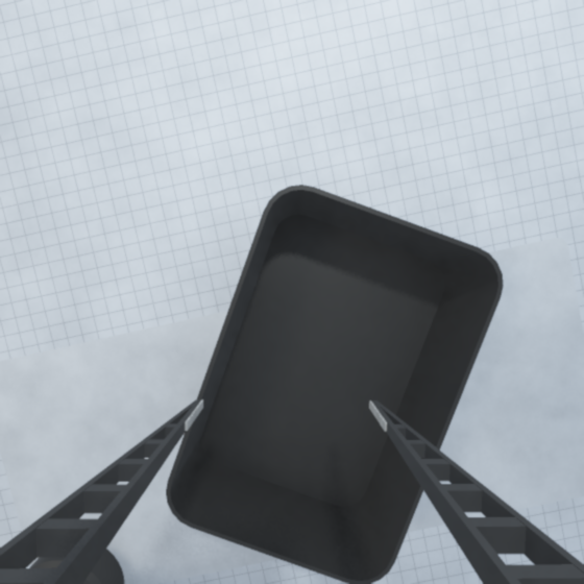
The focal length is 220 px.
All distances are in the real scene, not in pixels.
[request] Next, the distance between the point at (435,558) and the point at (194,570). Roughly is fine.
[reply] 23 cm
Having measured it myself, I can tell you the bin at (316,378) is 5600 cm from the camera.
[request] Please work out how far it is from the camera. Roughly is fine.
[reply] Roughly 20 cm. The 5600 cm figure must have the wrong number or unit.
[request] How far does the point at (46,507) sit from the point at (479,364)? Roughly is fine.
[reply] 43 cm
